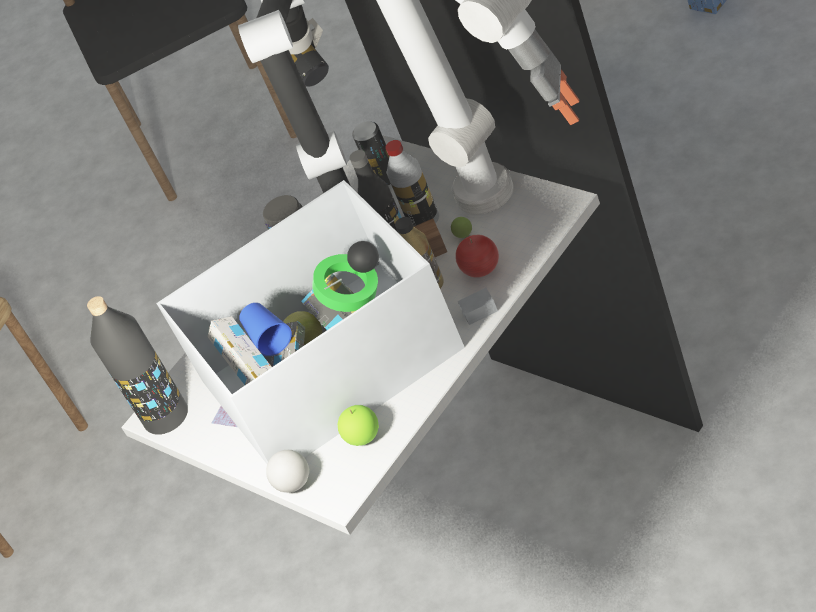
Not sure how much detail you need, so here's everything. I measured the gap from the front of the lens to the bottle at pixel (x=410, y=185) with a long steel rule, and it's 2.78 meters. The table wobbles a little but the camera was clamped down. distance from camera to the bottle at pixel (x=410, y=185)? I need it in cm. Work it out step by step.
Depth = 278.0 cm, as given
So the depth is 278.0 cm.
